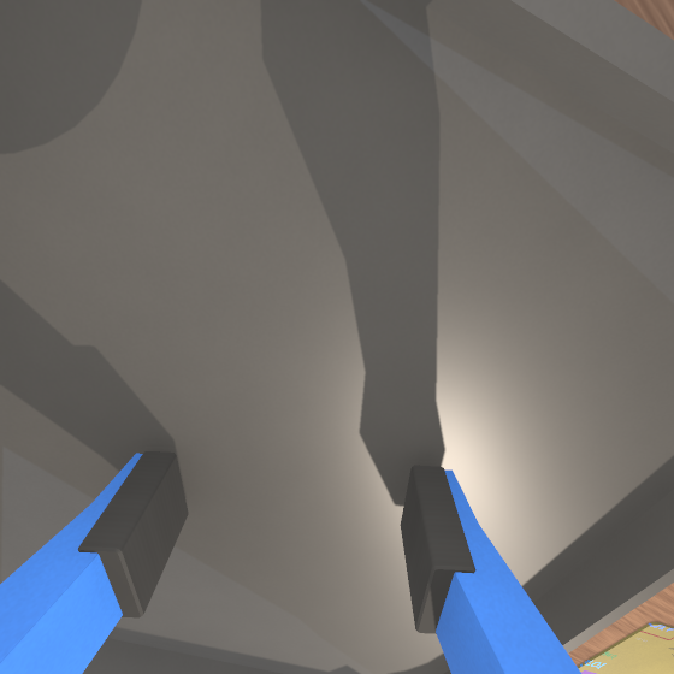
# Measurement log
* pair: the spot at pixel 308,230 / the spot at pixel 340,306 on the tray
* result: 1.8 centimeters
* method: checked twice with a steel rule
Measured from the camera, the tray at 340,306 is 8.2 centimeters away.
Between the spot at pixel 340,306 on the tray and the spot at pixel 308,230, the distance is 1.8 centimeters.
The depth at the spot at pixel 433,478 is 9.5 centimeters.
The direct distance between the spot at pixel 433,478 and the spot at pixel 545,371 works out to 3.9 centimeters.
